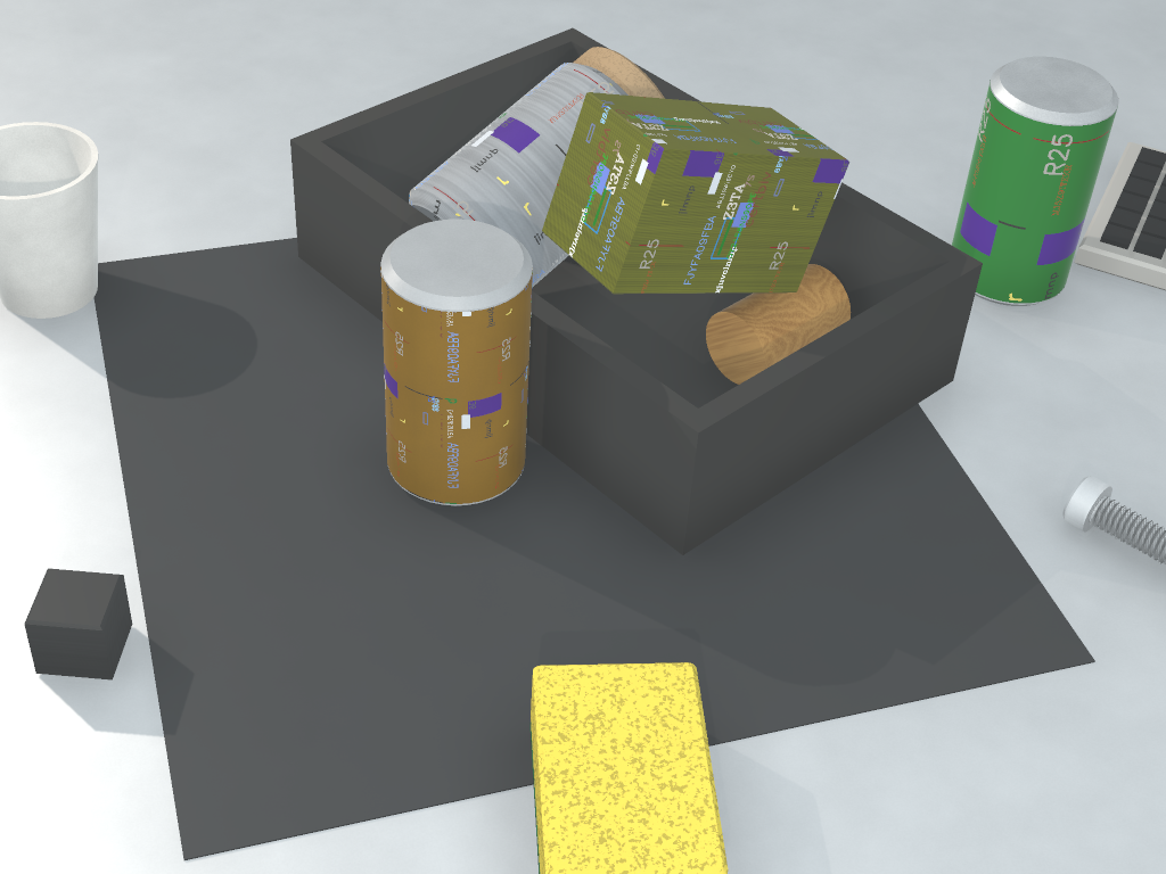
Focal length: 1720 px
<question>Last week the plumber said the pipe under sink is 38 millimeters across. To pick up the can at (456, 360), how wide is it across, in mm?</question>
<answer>64</answer>
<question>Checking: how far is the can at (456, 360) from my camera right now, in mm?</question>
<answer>743</answer>
